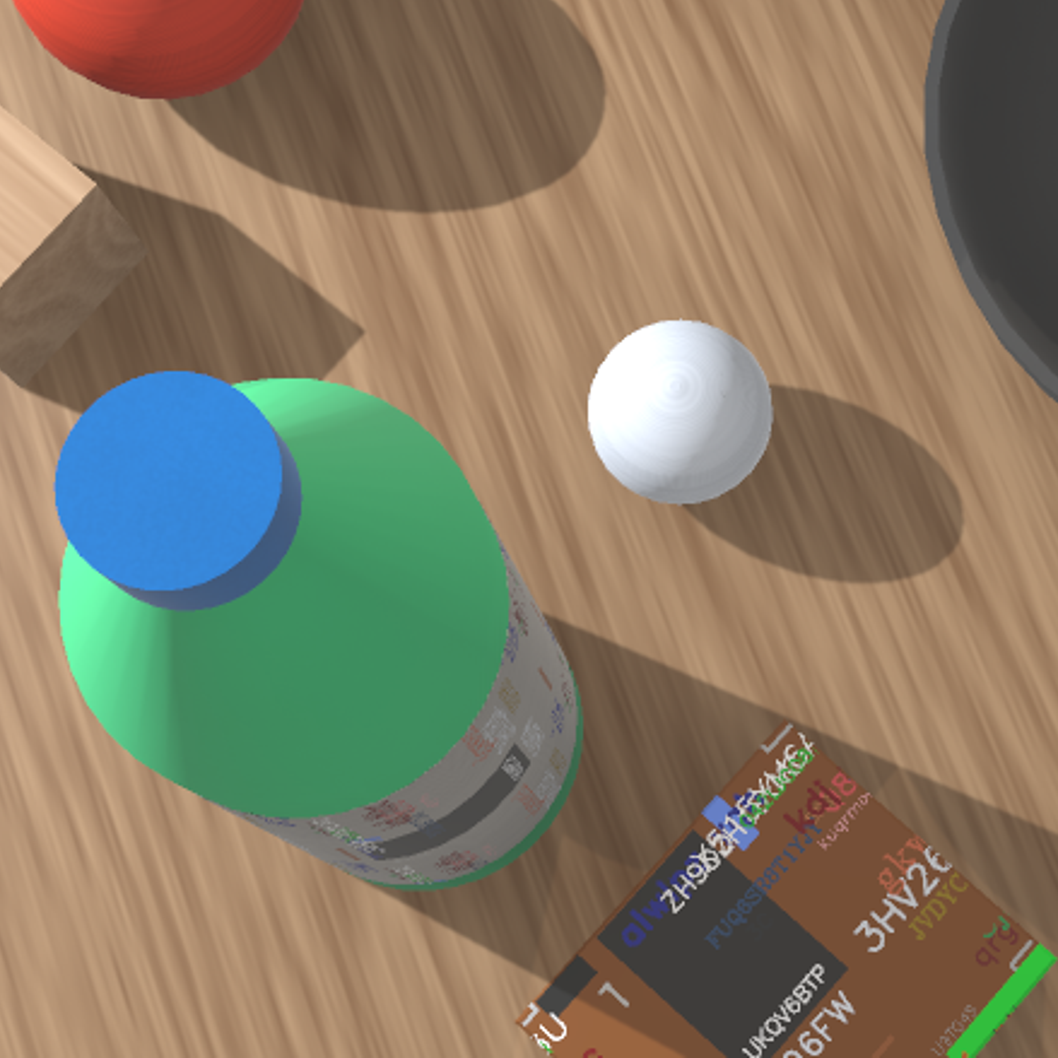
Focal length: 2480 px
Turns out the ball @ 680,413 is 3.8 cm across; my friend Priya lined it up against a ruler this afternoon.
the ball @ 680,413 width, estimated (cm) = 3.8
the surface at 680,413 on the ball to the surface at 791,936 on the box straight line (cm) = 10.9
